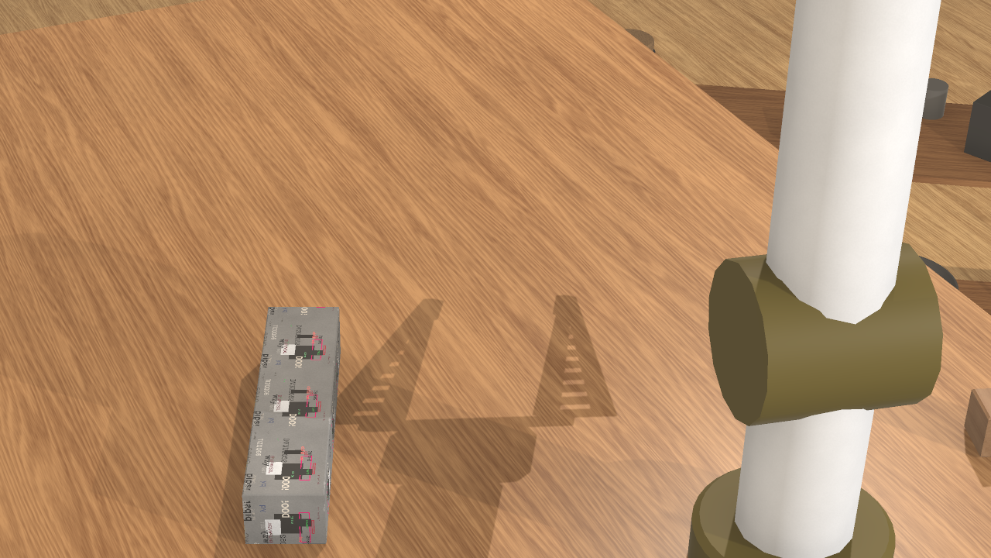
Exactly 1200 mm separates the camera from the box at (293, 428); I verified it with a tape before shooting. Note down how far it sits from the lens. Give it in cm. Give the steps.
Distance ≈ 120.0 cm (as stated)
No estimate is needed, so the answer is 120.0 cm.
